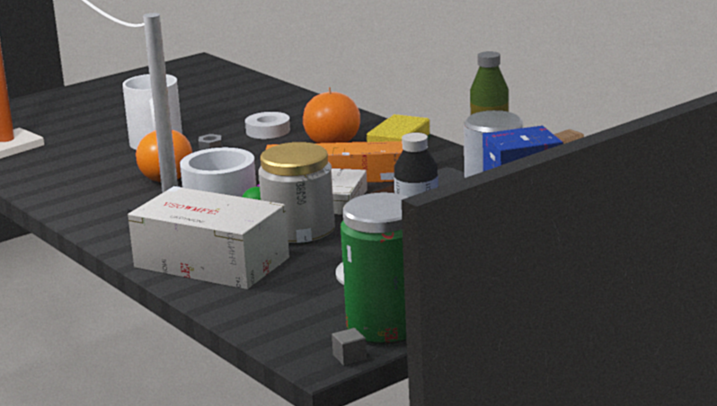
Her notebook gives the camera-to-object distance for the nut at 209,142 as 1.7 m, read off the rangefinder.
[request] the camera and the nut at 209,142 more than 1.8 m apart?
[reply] nope
